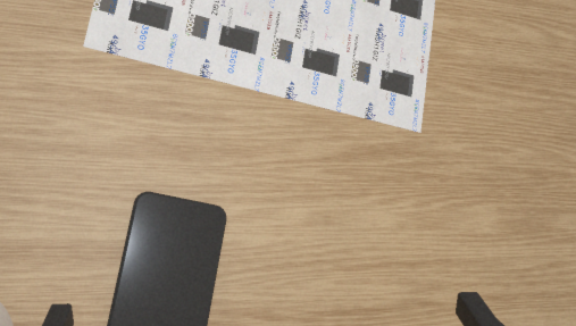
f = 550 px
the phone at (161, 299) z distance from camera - 15.7 inches.
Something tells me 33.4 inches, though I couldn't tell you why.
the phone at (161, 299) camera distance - 15.7 inches.
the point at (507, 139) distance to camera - 21.2 inches.
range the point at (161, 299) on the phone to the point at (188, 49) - 7.6 inches.
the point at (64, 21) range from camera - 15.6 inches.
